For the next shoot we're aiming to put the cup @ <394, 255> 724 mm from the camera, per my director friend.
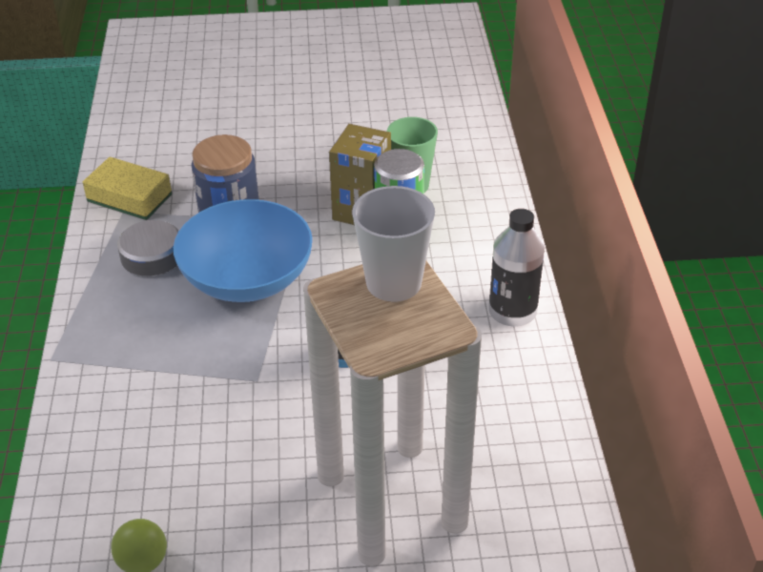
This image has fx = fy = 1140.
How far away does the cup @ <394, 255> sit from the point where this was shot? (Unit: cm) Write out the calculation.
Physical span ≈ 10.6 cm
Edges: (393, 186), (393, 300)
Apparent span = 300 − 186 = 114 px
Distance = focal length × physical span ÷ apparent span = 1140 × 10.6 ÷ 114 = 106.0 cm
